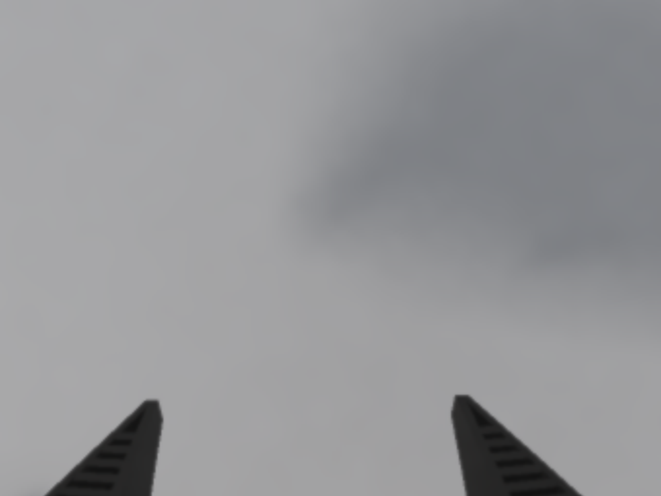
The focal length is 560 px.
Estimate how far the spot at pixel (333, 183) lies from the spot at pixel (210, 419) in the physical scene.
3.3 in.
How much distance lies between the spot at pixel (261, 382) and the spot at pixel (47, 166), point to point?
3.5 in.
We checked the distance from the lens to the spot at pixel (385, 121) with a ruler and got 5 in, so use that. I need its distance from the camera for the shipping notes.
5 in.
